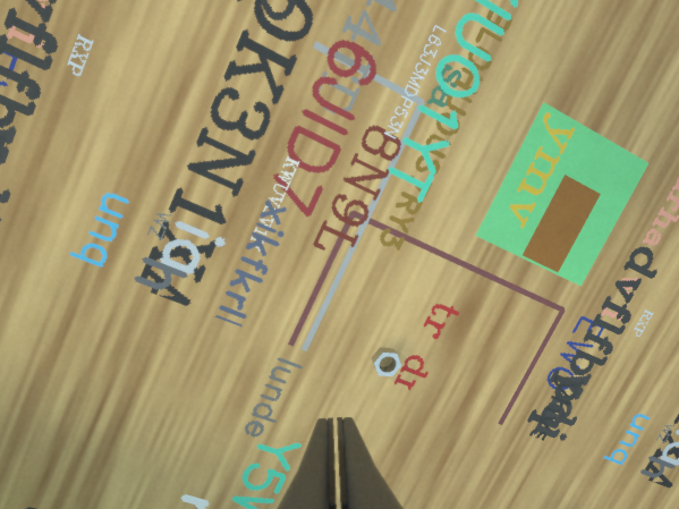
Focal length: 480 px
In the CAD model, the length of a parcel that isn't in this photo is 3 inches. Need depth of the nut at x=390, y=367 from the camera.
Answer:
It's 7.3 inches away.
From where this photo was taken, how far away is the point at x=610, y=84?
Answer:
7 inches.
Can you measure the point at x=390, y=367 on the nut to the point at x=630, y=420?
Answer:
~4.6 inches
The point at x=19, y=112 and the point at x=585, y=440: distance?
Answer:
Roughly 10 inches.
